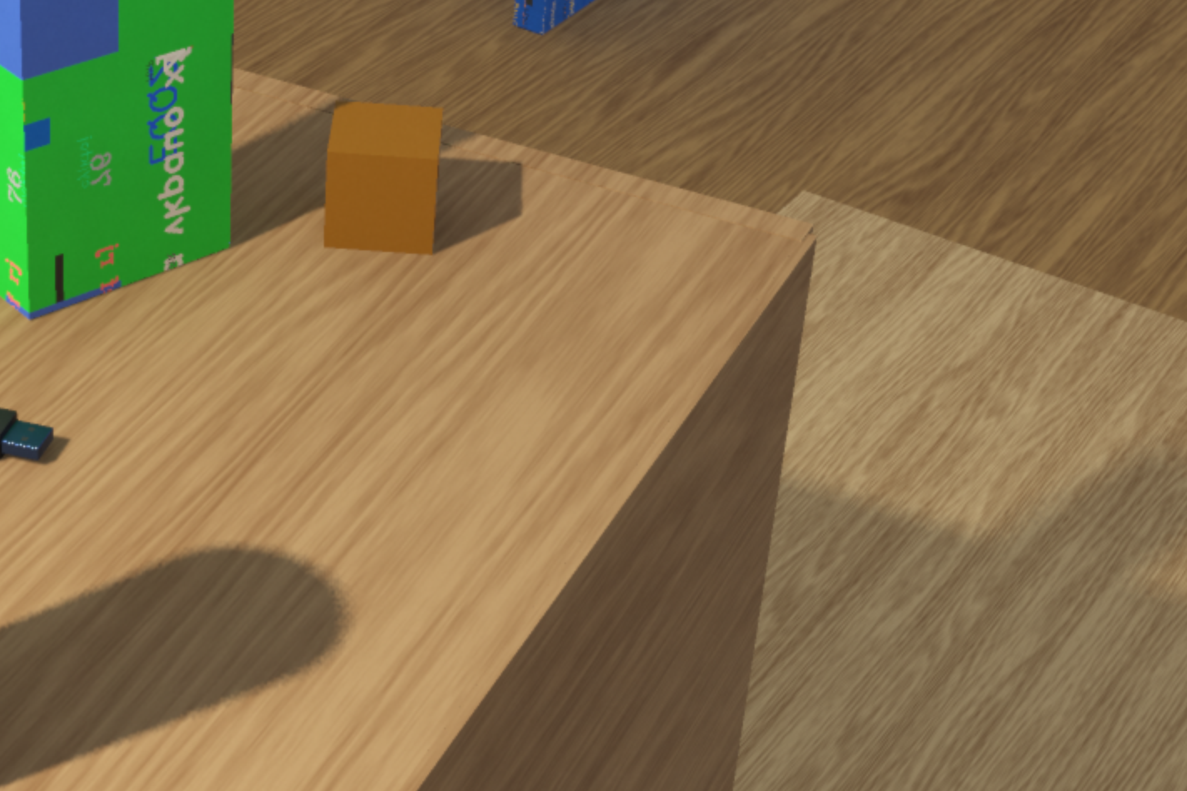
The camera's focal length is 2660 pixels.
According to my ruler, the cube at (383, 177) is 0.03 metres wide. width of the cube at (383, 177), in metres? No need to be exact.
0.03 metres
